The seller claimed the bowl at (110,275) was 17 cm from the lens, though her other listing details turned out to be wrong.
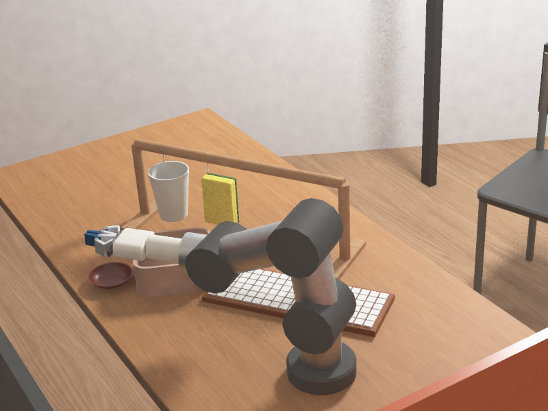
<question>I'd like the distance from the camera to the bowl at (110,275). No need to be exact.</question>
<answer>203 cm</answer>
